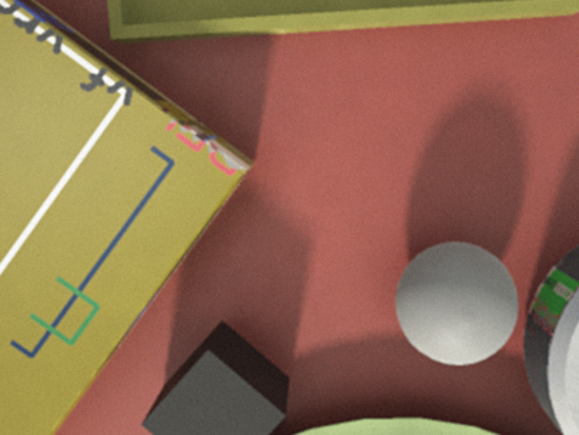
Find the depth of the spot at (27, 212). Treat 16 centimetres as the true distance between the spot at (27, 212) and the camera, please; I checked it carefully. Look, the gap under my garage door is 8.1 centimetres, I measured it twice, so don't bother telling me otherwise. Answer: 16 centimetres.
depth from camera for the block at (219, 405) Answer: That's 16.5 centimetres.
